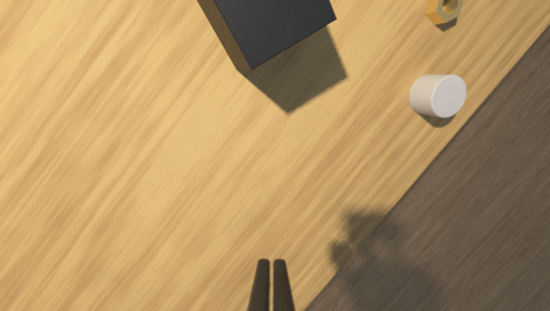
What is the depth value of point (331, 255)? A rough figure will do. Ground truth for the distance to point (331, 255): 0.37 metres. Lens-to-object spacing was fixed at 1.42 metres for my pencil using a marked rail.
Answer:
0.37 metres
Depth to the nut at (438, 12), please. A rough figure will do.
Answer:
0.29 metres
